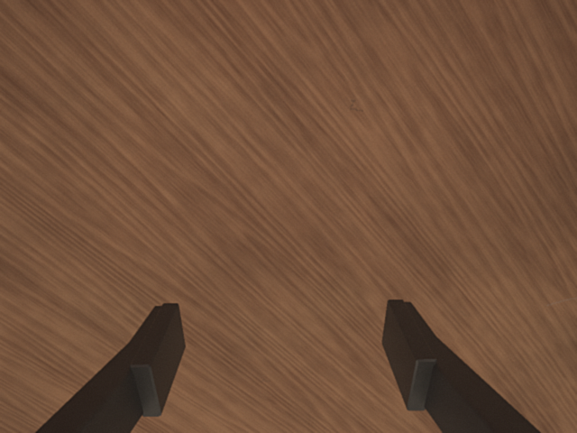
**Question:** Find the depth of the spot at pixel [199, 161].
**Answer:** ~12.5 cm

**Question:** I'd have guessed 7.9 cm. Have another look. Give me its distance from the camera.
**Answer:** ~12.5 cm

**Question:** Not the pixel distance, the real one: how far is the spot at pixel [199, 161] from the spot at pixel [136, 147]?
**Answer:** ~2.4 cm

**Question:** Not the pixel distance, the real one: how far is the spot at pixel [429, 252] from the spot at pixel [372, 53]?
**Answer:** ~8.4 cm

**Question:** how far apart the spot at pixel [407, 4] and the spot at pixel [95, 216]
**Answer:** ~13.9 cm

